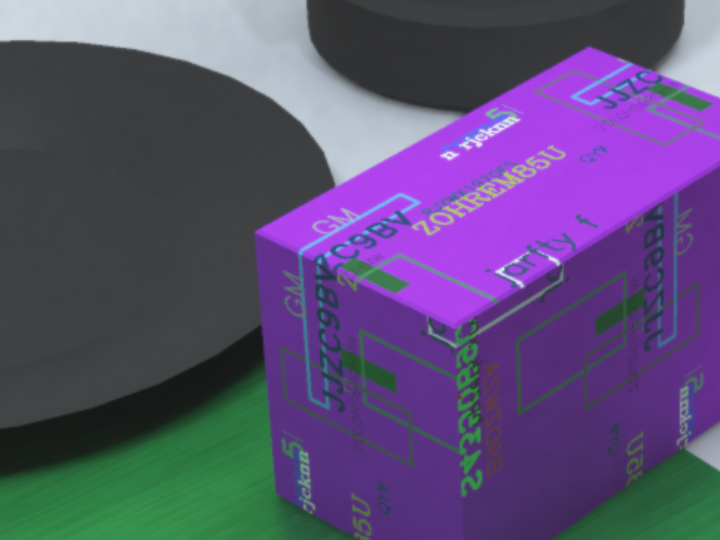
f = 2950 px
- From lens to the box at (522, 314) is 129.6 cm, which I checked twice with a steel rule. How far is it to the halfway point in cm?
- 64.8 cm
